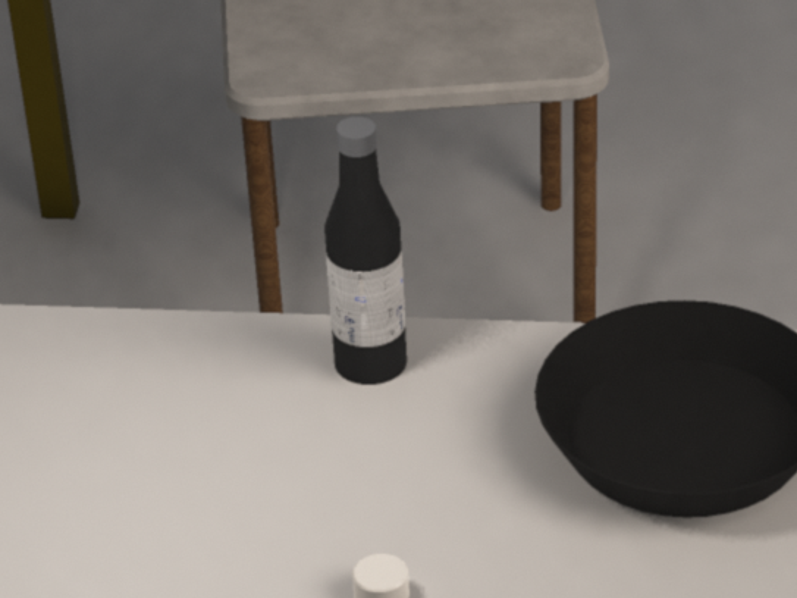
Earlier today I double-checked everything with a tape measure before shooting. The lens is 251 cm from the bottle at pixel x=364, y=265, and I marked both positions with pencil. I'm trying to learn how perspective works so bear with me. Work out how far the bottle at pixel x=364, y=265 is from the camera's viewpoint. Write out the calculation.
Distance from the camera = 251.0 cm (given)
So the depth is 251.0 cm.
